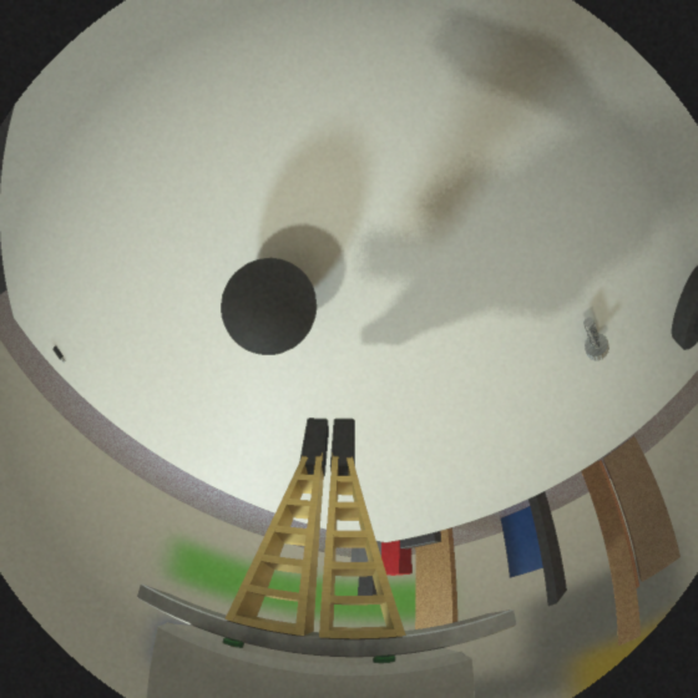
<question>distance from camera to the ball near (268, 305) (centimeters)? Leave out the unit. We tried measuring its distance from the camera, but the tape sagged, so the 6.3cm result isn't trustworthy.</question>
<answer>8.8</answer>
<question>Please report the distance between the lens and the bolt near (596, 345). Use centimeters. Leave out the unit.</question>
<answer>11.3</answer>
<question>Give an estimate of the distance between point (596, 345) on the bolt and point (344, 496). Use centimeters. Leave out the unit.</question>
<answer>30.2</answer>
